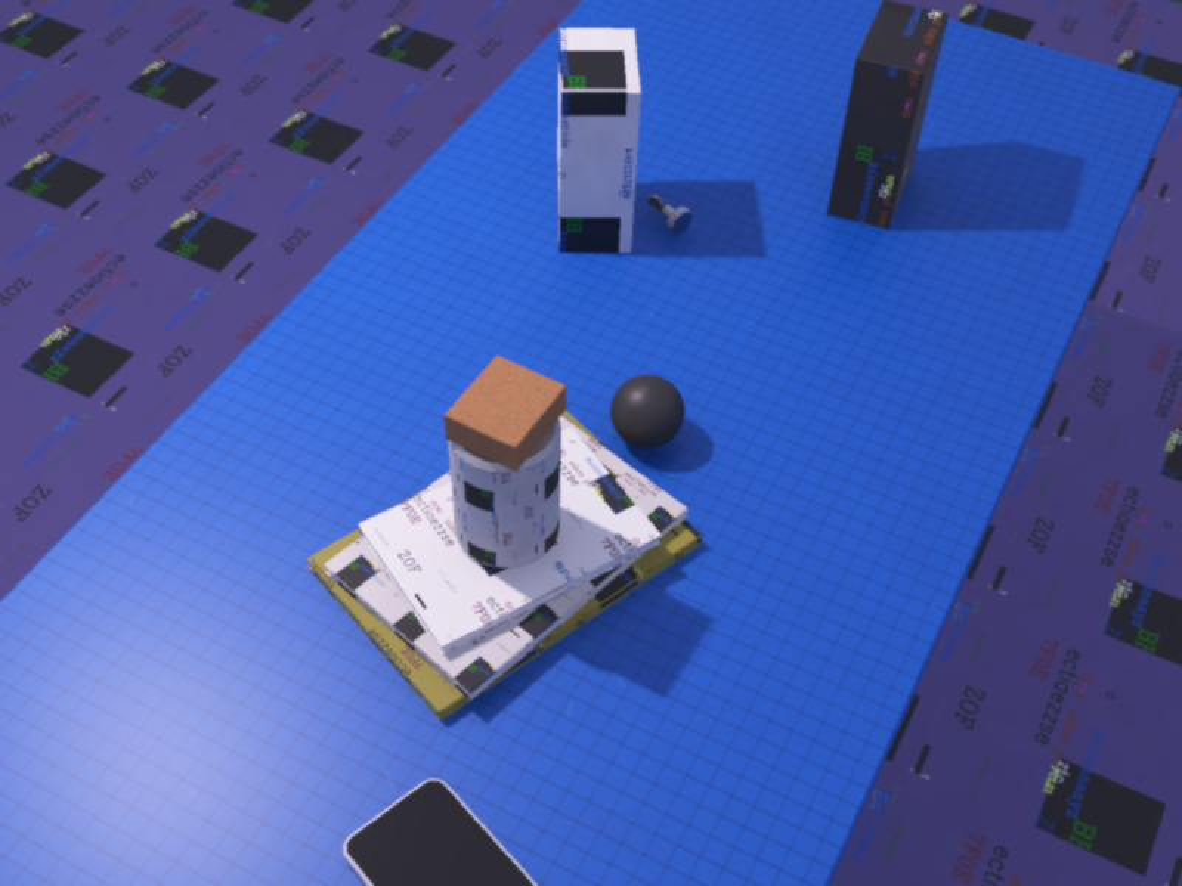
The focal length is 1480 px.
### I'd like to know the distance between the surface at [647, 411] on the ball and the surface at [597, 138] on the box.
approx. 24.4 cm

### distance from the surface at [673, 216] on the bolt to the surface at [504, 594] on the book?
approx. 43.3 cm

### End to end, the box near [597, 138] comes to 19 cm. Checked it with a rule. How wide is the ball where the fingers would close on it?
approx. 5.6 cm

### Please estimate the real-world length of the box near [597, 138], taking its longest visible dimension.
19 cm

